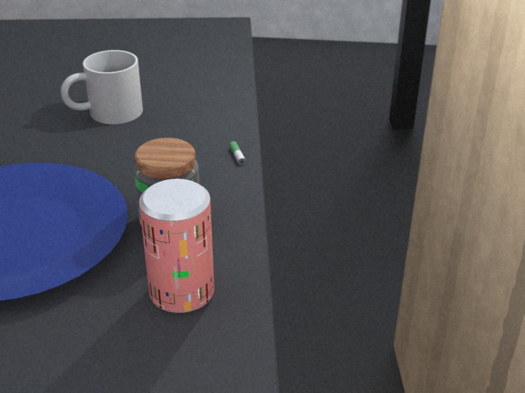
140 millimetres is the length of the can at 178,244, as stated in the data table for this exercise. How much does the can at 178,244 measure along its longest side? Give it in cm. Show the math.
True size = 14.0 cm (from the question)
There's nothing to calculate: the length is 14.0 cm.
